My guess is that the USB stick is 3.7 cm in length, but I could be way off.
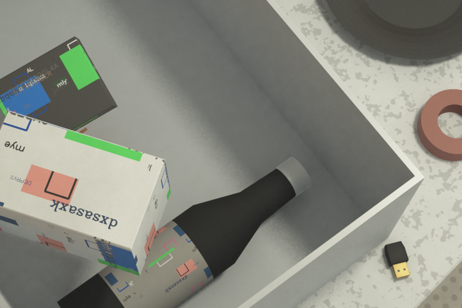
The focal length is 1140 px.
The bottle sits 91.7 cm from the camera.
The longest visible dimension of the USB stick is 3 cm.
